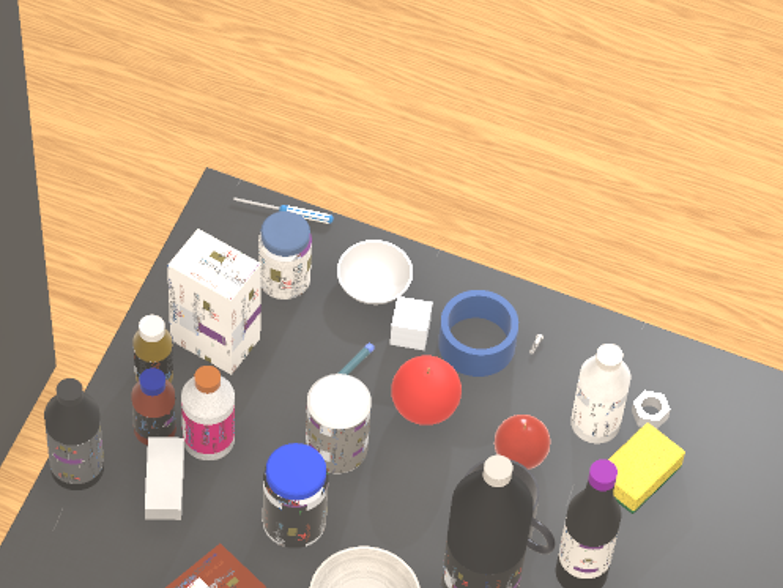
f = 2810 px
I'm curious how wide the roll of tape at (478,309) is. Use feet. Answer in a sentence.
Width-wise, the roll of tape at (478,309) comes in at 0.3 feet.
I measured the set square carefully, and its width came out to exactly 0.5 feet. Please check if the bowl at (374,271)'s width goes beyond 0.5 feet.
No
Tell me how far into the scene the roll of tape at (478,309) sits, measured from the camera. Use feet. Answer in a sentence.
The camera depth at the roll of tape at (478,309) is 11.1 feet.
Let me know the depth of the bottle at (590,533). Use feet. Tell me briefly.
The bottle at (590,533) is at a depth of 10.2 feet.
